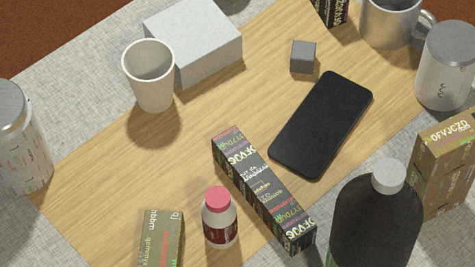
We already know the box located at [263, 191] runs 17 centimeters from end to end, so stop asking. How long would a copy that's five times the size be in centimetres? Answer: 85 centimetres
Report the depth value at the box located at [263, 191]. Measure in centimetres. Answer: About 101.5 centimetres
